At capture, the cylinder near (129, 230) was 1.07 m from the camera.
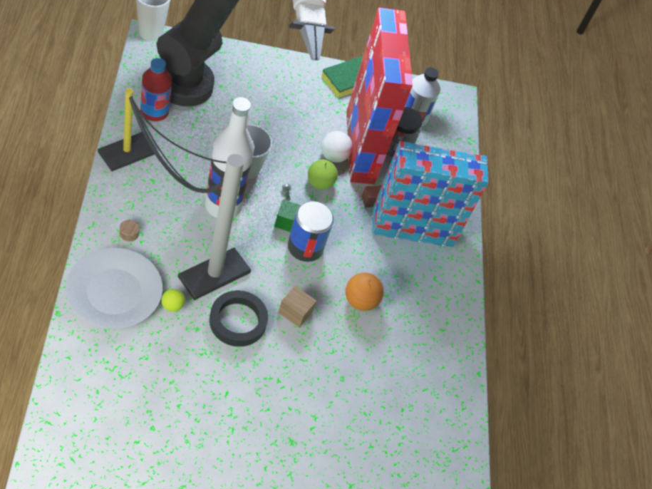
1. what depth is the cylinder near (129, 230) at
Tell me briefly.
According to the information above, 1.07 m.
